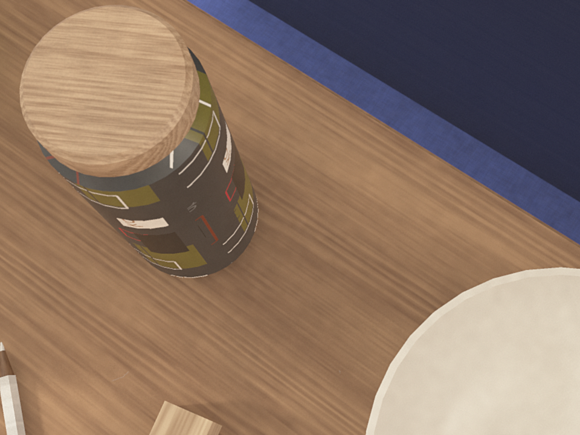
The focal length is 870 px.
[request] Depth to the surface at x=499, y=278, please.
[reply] Somewhere near 34 cm.
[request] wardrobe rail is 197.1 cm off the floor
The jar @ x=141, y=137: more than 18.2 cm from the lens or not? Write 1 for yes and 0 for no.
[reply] 1
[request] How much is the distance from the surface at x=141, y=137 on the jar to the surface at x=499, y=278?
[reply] It comes to 15.5 cm.
